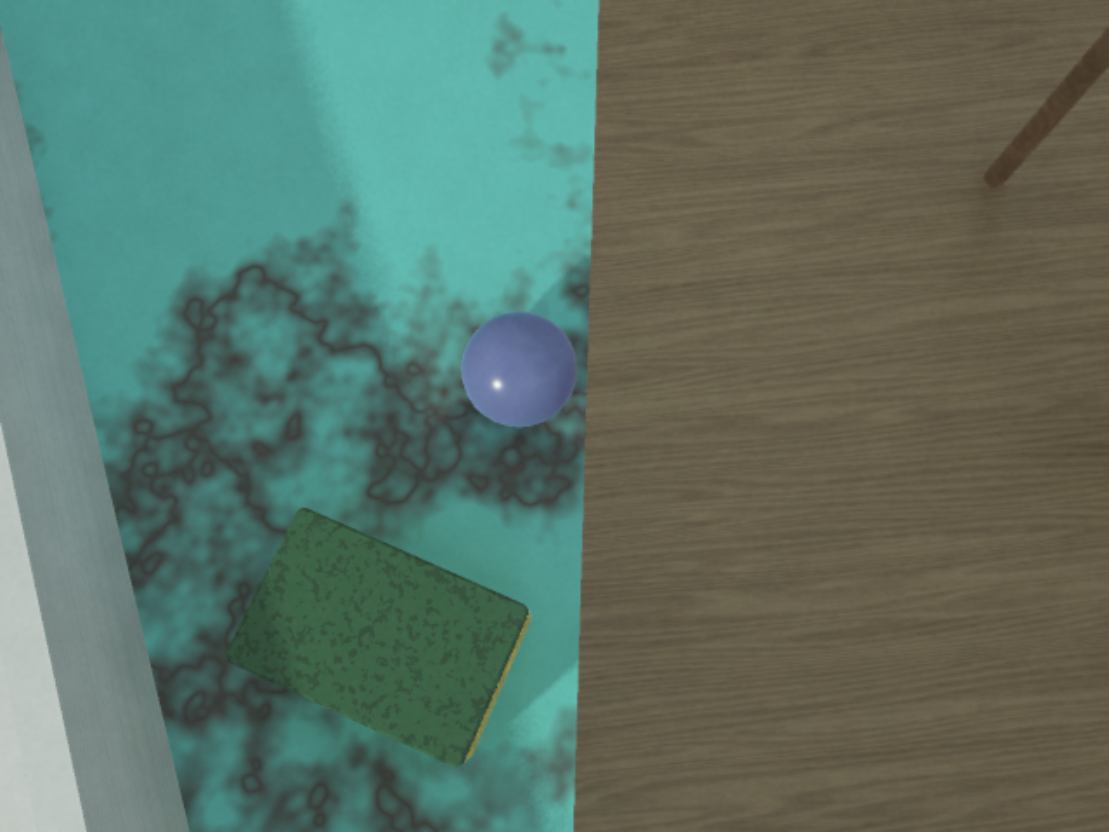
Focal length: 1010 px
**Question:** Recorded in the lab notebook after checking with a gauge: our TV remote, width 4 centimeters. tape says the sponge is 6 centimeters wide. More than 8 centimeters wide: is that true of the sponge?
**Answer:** No.

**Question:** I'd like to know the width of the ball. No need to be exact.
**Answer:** Approx. 4 centimeters.

